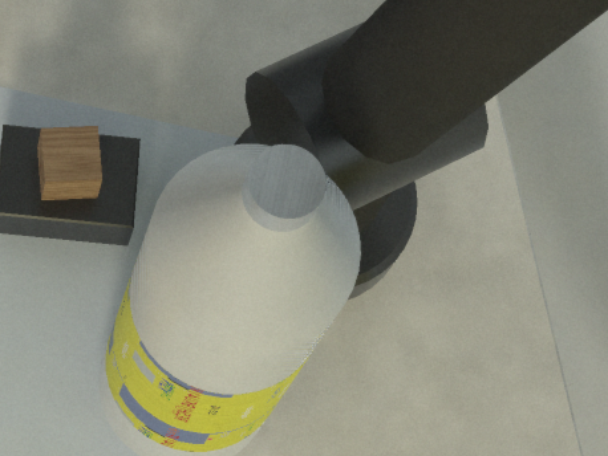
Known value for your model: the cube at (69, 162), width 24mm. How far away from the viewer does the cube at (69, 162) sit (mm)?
892mm
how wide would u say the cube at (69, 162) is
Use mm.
24mm
